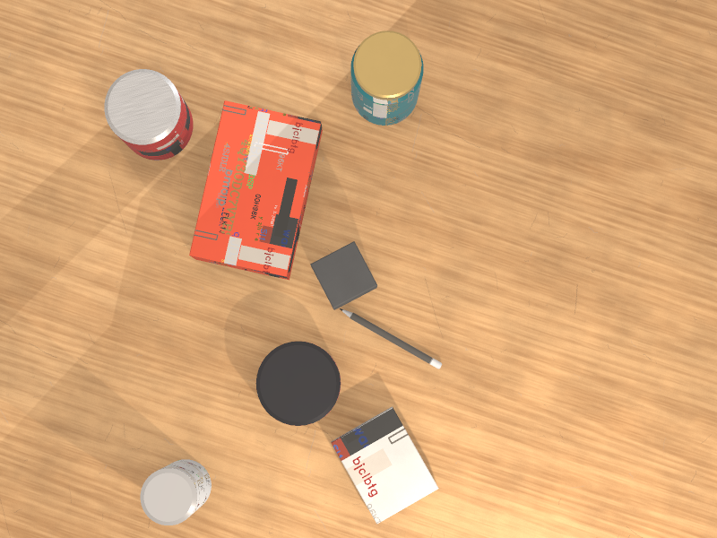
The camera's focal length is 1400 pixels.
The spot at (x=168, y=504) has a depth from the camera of 1.3 metres.
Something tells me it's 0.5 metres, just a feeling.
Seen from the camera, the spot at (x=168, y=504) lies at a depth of 1.3 metres.
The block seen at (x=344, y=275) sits 1.4 metres from the camera.
